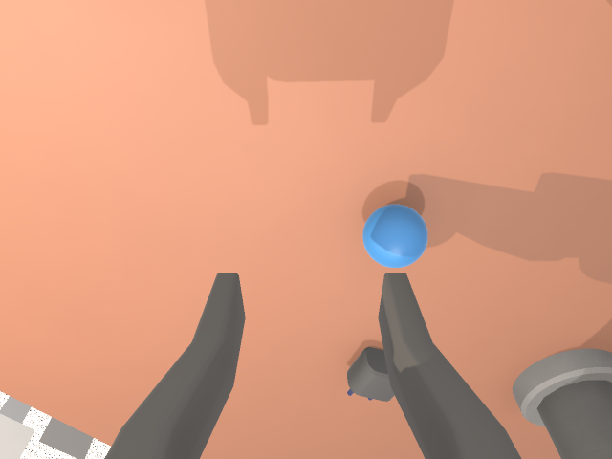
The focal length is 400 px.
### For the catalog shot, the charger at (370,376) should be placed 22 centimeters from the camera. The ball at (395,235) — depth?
roughly 21 centimeters

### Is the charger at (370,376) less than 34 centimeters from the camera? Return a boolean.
true

